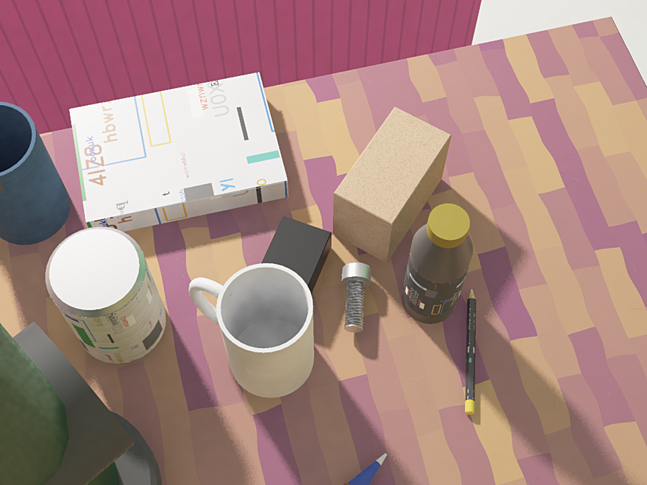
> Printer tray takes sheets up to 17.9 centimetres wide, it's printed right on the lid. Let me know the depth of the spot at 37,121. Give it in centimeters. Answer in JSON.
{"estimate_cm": 132.1}
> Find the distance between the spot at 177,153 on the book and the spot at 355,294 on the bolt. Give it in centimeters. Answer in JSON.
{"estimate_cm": 20.6}
